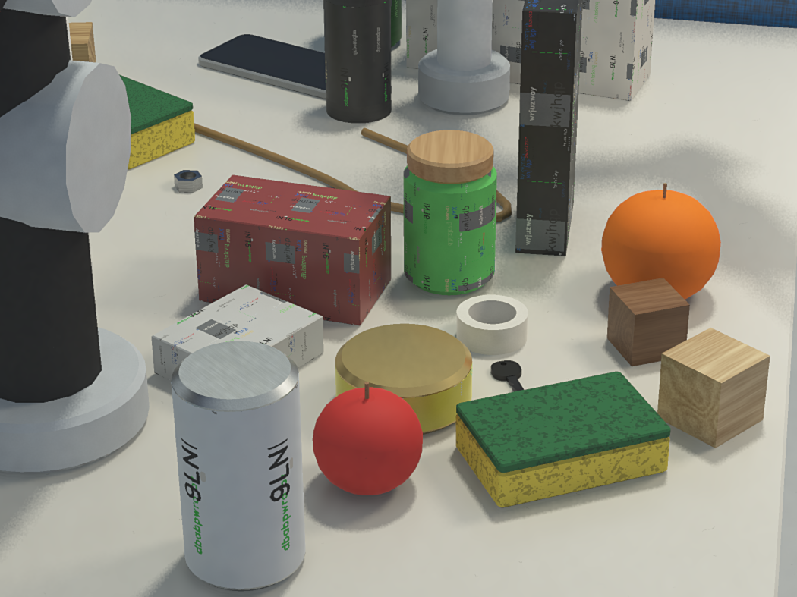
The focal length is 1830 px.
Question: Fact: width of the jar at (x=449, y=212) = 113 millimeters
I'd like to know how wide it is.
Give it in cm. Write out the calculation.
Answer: True size = 11.3 cm (your figure)
No estimate is needed, so the answer is 11.3 cm.
